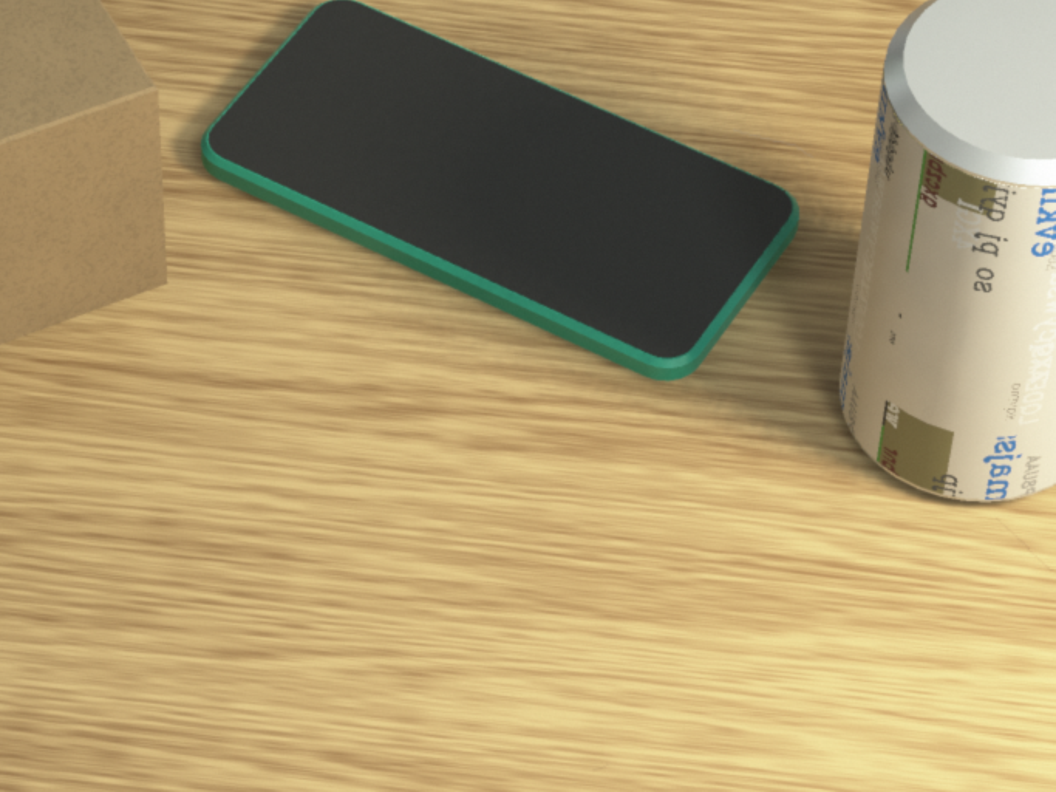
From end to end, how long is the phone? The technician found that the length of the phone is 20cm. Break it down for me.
True size = 20.0 cm, as given
There's nothing to calculate: the length is 20.0 cm.
